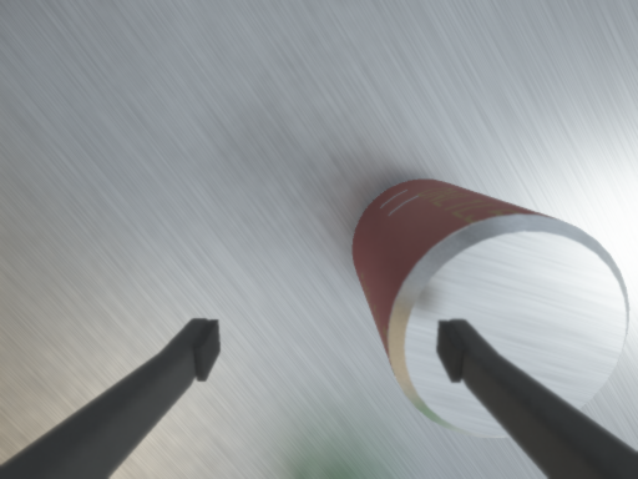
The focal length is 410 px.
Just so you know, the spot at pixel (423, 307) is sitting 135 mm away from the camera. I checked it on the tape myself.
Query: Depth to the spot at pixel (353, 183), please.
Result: 250 mm
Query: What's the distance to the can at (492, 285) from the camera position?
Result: 134 mm
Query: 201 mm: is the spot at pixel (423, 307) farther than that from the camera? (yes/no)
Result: no
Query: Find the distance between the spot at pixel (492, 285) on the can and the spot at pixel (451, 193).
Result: 61 mm
